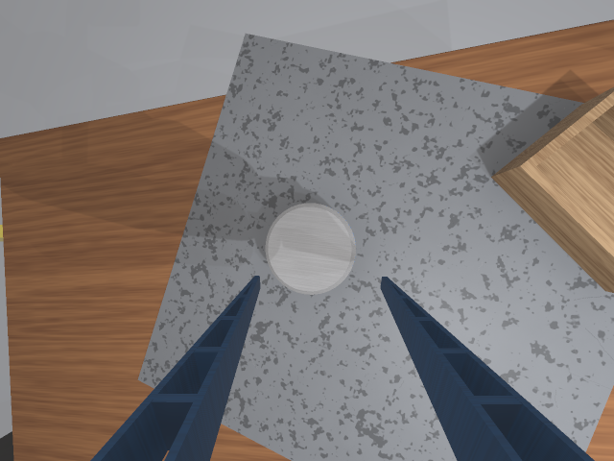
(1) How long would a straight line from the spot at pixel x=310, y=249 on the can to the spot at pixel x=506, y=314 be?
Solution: About 7.6 inches apart.
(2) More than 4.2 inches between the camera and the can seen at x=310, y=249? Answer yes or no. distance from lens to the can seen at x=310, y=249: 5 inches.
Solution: Yes
